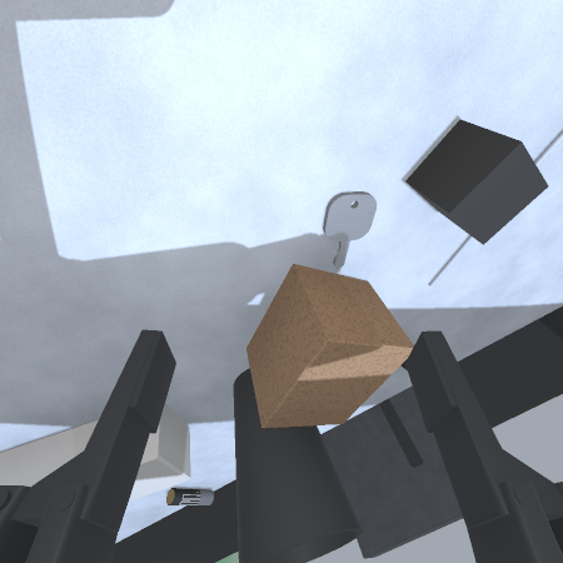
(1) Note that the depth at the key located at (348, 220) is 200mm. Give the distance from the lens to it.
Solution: 200mm
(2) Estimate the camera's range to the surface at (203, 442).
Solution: around 358mm
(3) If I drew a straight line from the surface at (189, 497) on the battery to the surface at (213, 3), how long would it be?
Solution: around 513mm
